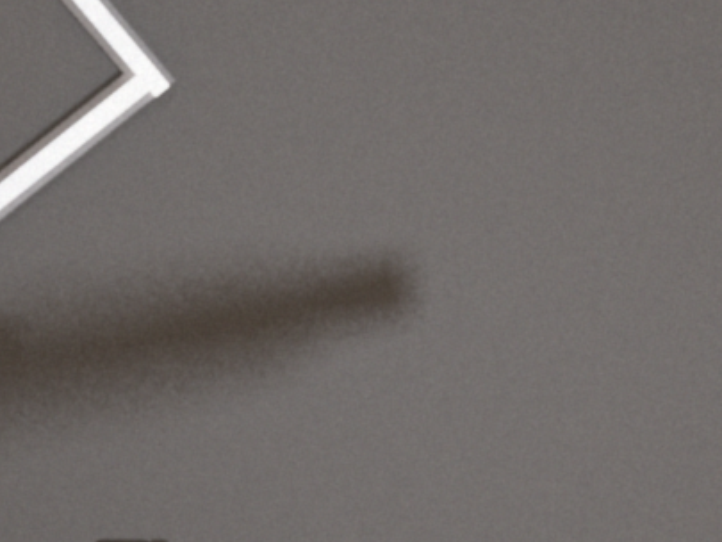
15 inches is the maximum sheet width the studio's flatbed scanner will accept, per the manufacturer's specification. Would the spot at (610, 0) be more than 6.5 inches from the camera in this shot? Yes.
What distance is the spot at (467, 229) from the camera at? 9.4 inches.
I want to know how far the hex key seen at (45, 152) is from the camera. 8.3 inches.
